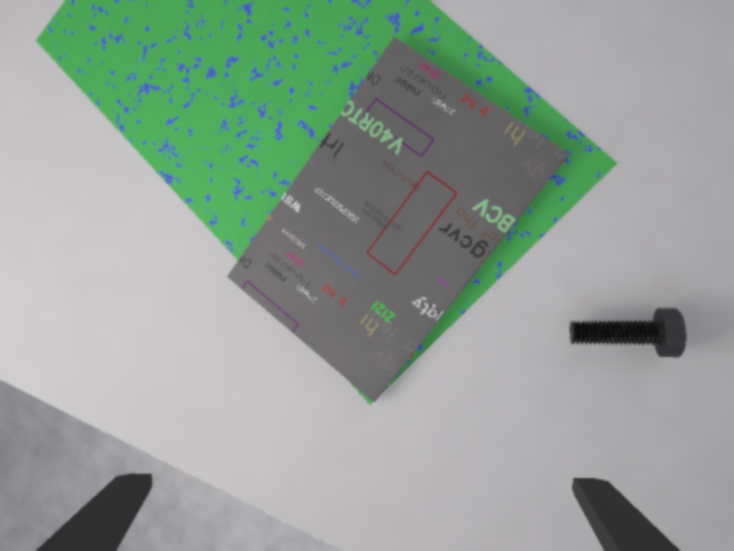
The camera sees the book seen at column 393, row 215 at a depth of 15 in.
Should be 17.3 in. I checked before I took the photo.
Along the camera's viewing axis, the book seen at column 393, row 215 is 17.3 in out.
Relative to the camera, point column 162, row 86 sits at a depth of 19.9 in.
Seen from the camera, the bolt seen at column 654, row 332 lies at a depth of 14.9 in.
